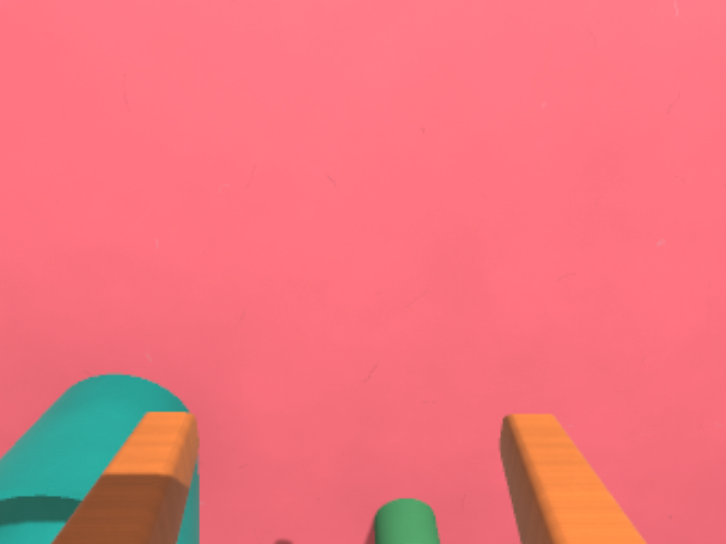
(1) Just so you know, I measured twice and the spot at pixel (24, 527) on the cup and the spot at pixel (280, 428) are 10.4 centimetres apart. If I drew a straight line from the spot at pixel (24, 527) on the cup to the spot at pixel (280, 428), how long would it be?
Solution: 10.4 centimetres
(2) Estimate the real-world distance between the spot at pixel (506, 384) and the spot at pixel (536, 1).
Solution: about 14.1 centimetres
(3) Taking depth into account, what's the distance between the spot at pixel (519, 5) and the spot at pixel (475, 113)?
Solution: about 3.4 centimetres
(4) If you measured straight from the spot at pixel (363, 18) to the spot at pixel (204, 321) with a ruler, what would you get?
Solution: about 12.1 centimetres
